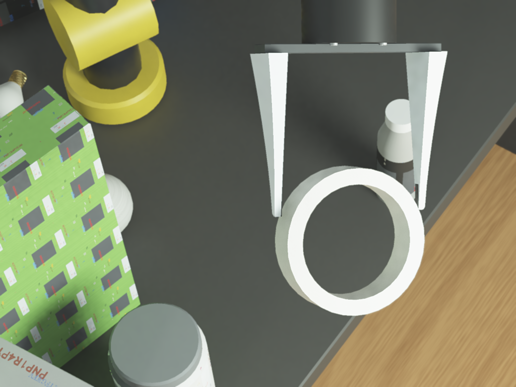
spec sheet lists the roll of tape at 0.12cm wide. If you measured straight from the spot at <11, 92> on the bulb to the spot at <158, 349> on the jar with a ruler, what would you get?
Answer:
Approximately 42.3cm.
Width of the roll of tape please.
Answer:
It looks closer to 9.9cm, so I'd double-check that 0.12cm.
